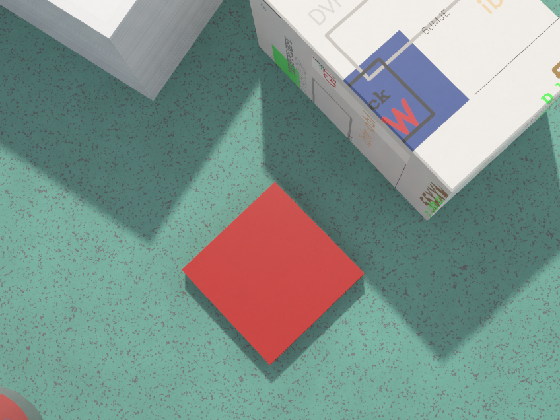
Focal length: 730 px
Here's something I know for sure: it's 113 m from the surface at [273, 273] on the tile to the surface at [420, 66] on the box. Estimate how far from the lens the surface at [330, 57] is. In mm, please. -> Approx. 286 millimeters
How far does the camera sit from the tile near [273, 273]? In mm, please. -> Approx. 332 millimeters
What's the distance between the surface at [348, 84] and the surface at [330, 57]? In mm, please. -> Approx. 13 millimeters
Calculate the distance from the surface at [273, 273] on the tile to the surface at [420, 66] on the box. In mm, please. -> 113 m can't be right. It looks like about 113 millimeters.
